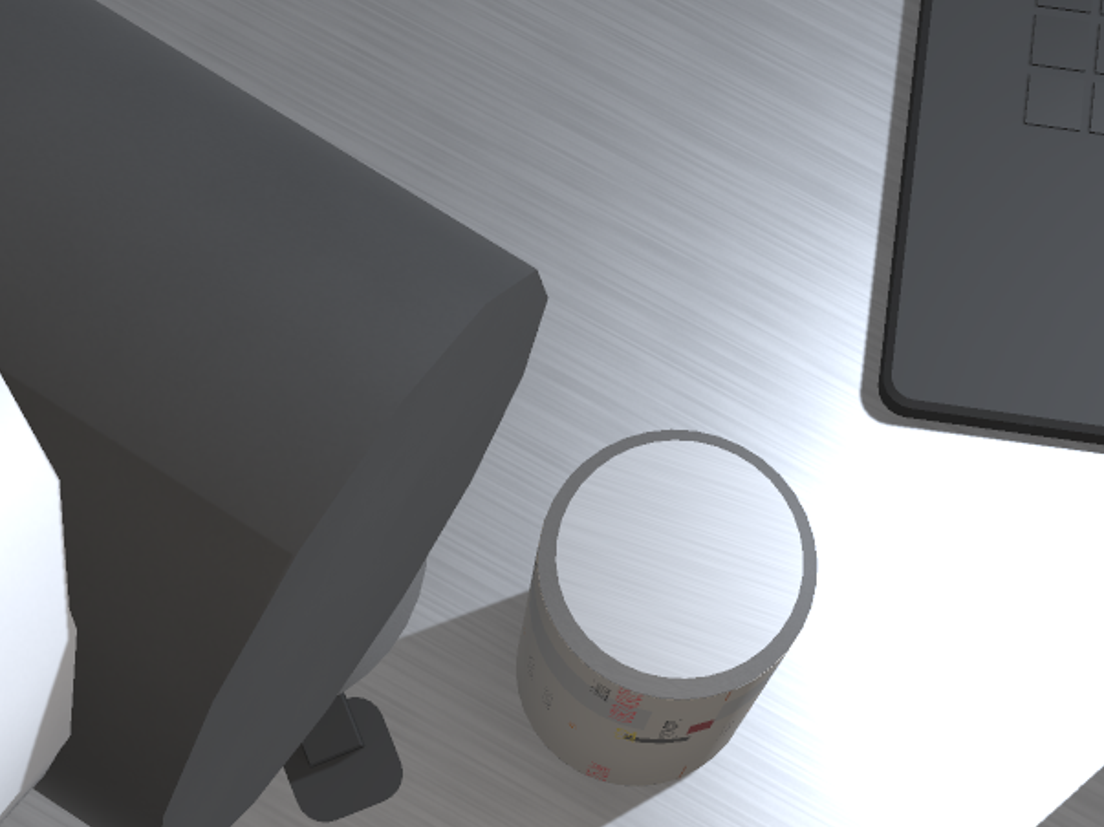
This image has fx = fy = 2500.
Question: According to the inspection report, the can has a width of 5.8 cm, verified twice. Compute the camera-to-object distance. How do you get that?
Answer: Physical size ~ 5.8 cm (from the question)
Endpoints: (542, 532), (768, 679)
Apparent size = sqrt((768 - 542)**2 + (679 - 532)**2) = 270 px
Distance from the camera = focal length * physical size / apparent size = 2500 * 5.8 / 270 = 53.7 cm
